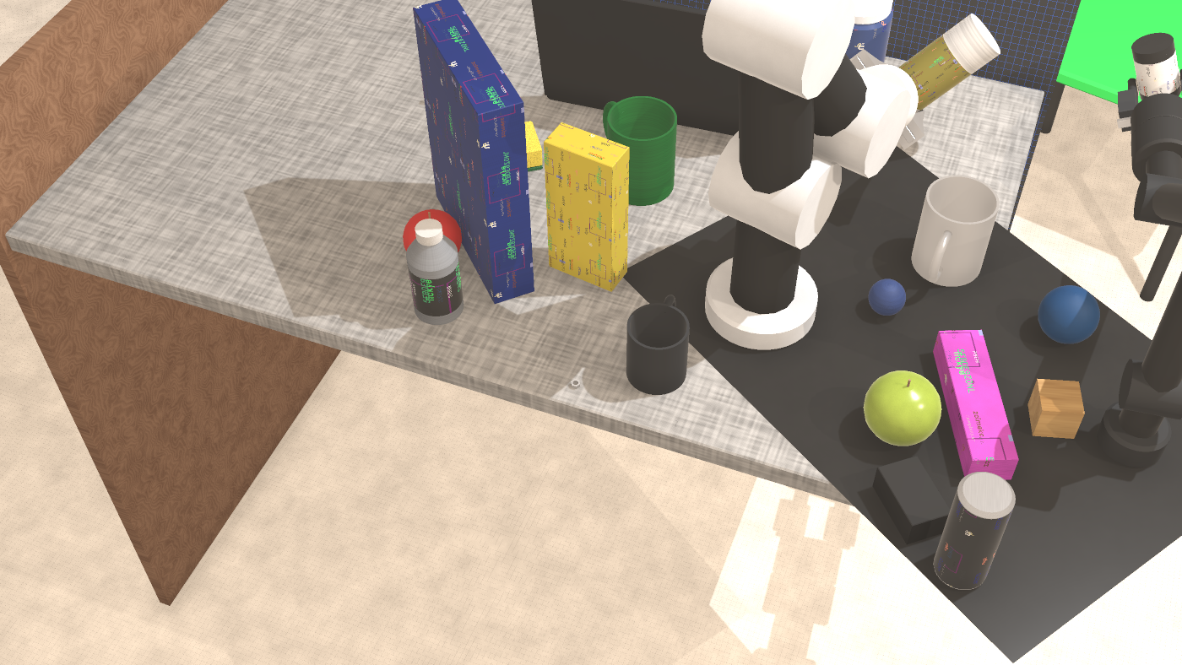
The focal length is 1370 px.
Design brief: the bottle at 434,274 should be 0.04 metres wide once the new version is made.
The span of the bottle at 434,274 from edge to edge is 0.06 metres.
